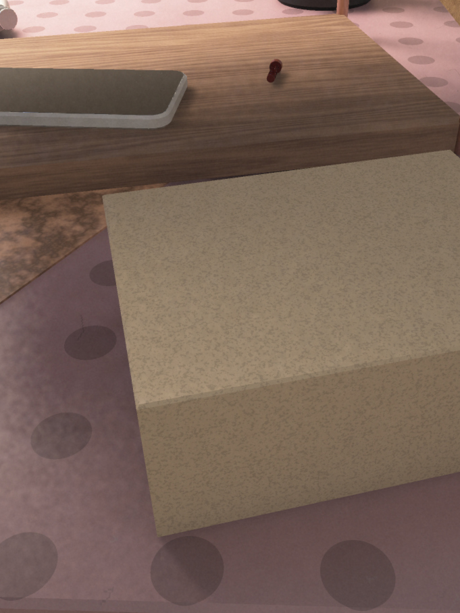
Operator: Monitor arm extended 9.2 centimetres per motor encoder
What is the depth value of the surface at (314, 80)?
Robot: 40.6 centimetres
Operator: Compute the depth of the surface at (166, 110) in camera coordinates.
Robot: 35.3 centimetres
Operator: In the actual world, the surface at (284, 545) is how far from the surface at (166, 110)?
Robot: 24.8 centimetres
